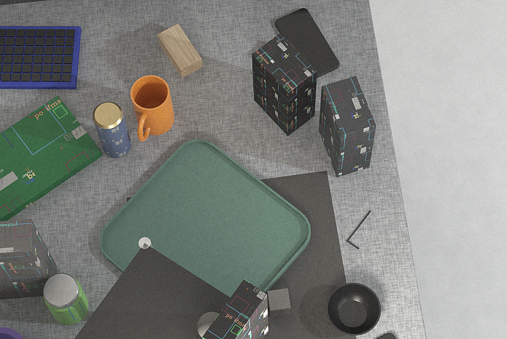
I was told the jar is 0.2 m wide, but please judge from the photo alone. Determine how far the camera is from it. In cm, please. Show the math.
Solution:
Physical size ~ 6.3 cm
Opposite edges: (48, 307), (82, 290)
Size in the image = sqrt((82 - 48)**2 + (307 - 290)**2) = 38 px
Focal length ~ 1200 px
Distance from the camera = focal length * physical size / size in the image = 1200 * 6.3 / 38 = 198.9 cm
